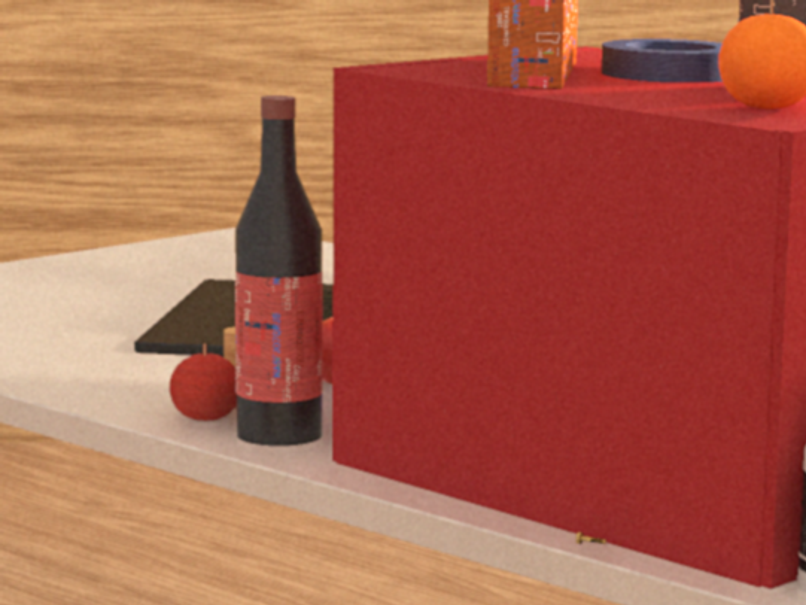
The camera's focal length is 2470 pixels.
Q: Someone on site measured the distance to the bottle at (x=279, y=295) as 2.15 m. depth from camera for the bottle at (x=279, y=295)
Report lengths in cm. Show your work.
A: Depth = 215.0 cm (as stated)
No estimate is needed, so the answer is 215.0 cm.
